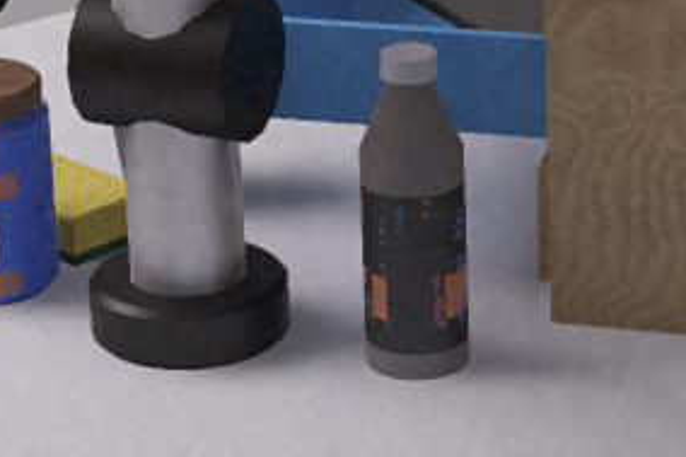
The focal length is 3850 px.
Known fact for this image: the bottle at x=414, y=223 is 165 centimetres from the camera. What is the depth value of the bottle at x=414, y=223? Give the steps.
Depth = 165.0 cm (as stated)
Answer: 165.0 cm
